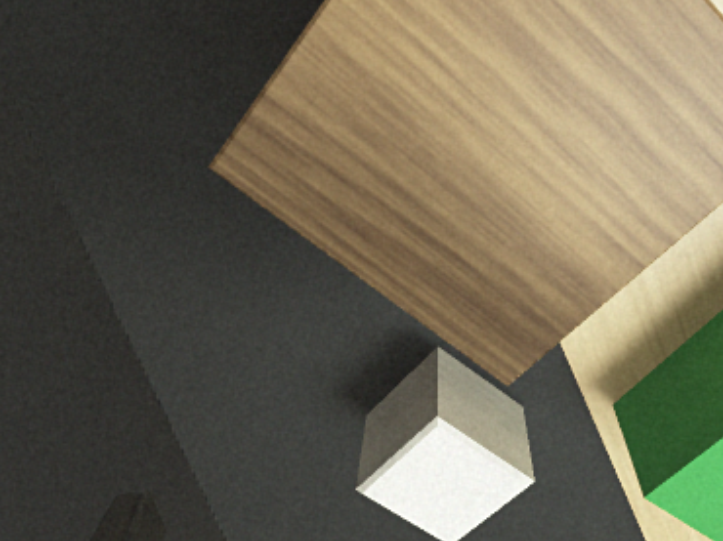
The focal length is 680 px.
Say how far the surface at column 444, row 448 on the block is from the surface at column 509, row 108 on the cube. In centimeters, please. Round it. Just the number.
9
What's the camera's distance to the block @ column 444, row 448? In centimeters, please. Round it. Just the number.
16
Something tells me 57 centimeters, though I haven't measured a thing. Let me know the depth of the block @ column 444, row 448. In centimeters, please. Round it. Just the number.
16
